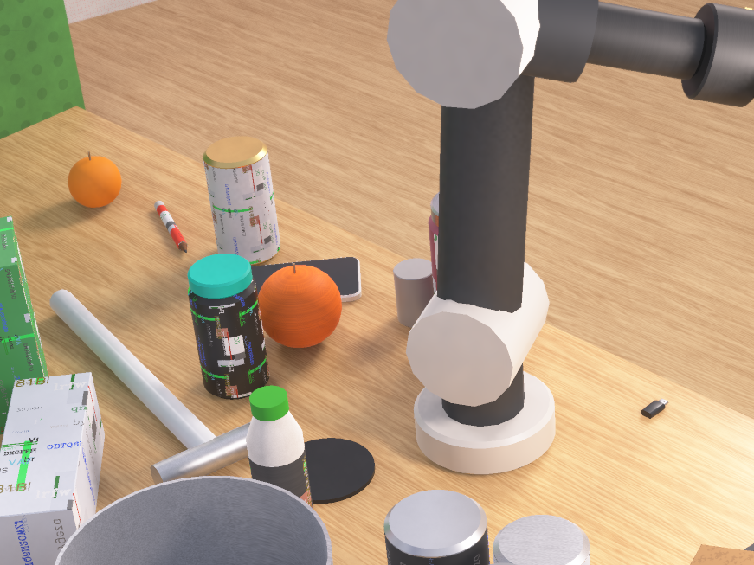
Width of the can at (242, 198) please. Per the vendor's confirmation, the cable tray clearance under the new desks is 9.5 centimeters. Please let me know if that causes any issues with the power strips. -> 7 centimeters
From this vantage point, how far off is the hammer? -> 153 centimeters
